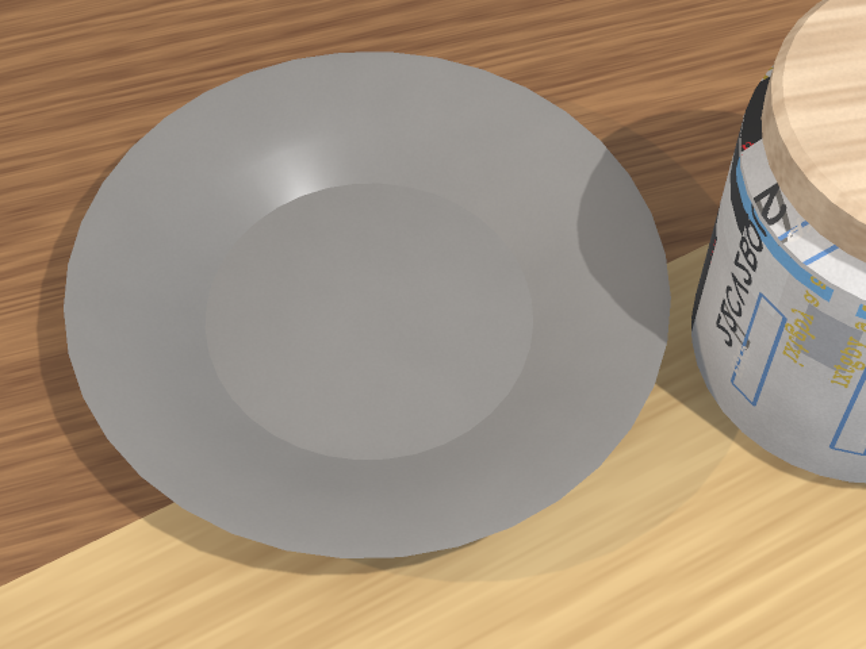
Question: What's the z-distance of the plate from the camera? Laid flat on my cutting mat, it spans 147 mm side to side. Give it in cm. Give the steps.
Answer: Physical span ≈ 14.7 cm (from the question)
Edge pixels: (64, 314), (670, 296)
Apparent span = √((670 - 64)² + (314 - 296)²) = 606 px
Focal length ≈ 1680 px
Distance from the camera = focal length · physical span / apparent span = 1680 · 14.7 / 606 = 40.8 cm
